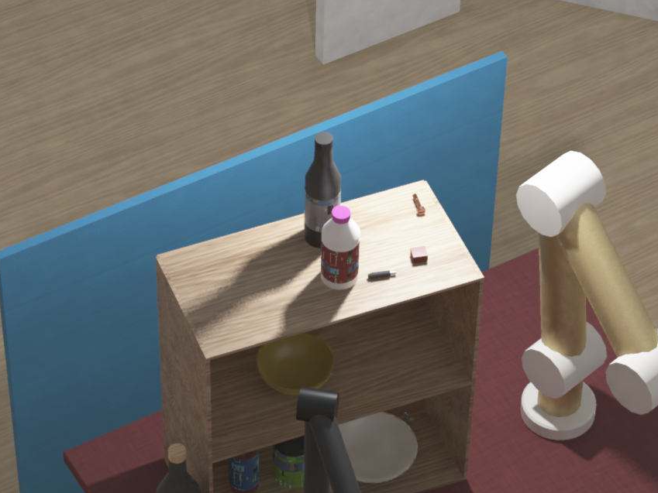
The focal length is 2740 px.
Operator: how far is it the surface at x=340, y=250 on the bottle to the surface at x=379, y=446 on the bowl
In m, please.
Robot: 0.64
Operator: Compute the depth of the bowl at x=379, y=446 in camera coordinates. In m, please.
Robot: 5
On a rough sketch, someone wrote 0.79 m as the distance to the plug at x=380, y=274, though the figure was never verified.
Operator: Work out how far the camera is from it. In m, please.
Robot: 4.56
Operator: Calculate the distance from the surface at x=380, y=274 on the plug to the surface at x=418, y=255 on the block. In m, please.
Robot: 0.08
